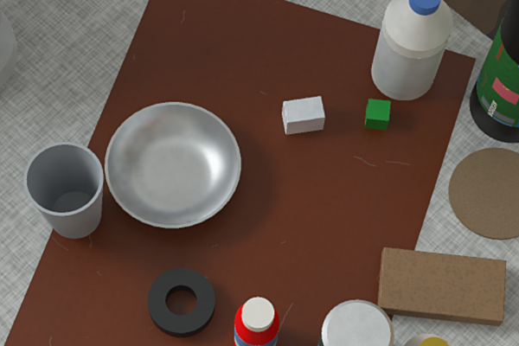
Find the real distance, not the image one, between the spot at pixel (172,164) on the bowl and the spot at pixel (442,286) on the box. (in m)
about 0.31 meters
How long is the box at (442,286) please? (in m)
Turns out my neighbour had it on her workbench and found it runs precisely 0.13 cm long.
About 0.13 meters, going by the photo. Is 0.13 cm a typo?
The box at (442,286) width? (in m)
about 0.07 meters
